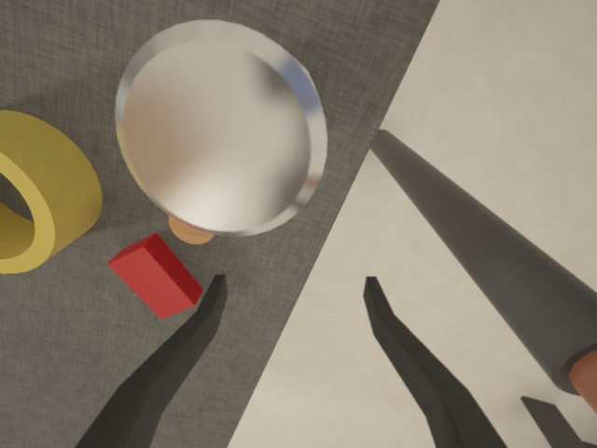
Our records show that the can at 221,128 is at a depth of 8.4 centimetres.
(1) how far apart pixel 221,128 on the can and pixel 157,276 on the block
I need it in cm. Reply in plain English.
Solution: Going straight from pixel 221,128 on the can to pixel 157,276 on the block covers 24.4 centimetres.
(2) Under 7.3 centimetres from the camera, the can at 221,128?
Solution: Nope
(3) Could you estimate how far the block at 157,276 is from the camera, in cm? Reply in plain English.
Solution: The camera sees the block at 157,276 at a depth of 28.4 centimetres.
